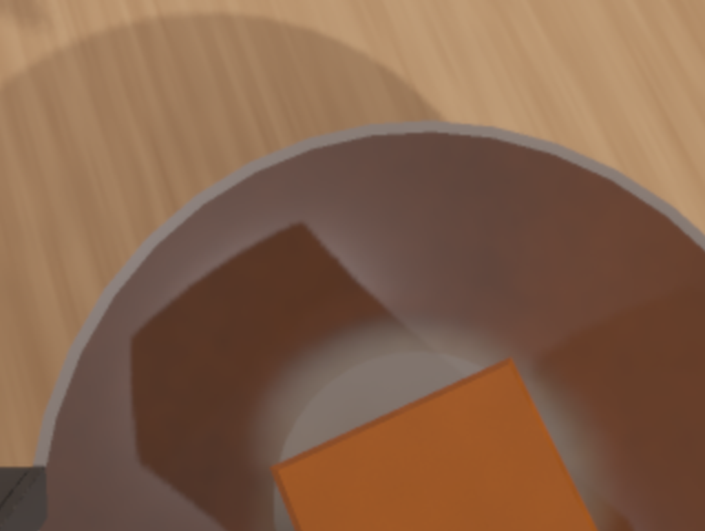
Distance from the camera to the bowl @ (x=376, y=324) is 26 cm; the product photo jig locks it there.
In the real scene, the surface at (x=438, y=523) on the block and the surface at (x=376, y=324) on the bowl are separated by 7.6 cm, point to point.
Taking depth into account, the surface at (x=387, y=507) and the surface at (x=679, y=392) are 8.9 cm apart.
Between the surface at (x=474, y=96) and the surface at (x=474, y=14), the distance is 2.8 cm.
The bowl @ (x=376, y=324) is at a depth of 26 cm.
